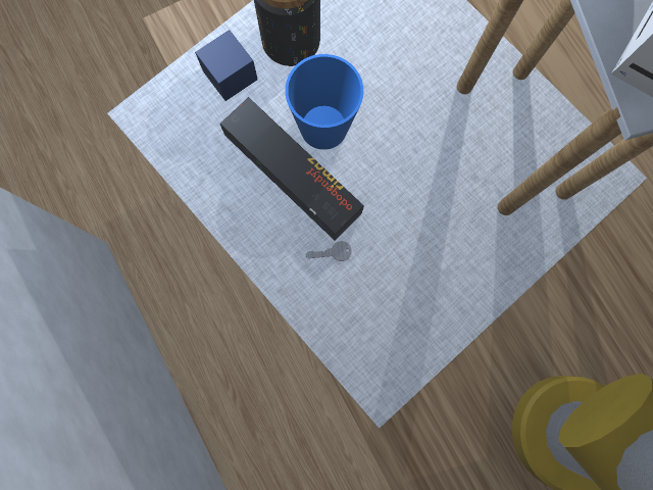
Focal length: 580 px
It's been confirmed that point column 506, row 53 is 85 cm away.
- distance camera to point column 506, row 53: 85 cm
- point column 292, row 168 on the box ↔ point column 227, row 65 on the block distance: 16.6 cm
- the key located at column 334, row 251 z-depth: 79 cm
